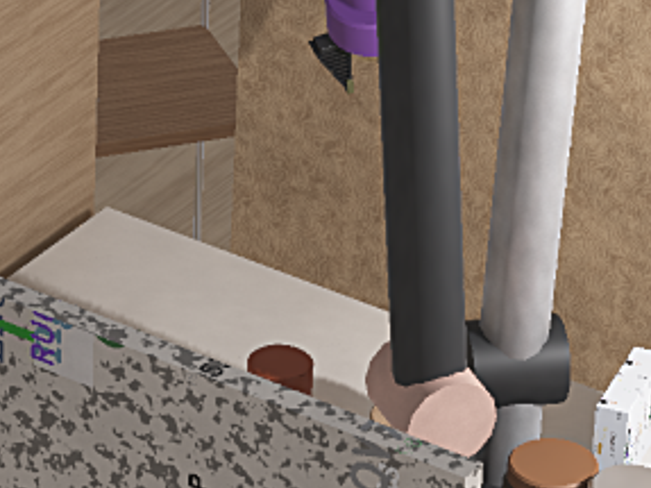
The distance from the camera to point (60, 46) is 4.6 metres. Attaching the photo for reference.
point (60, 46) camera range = 4.6 metres
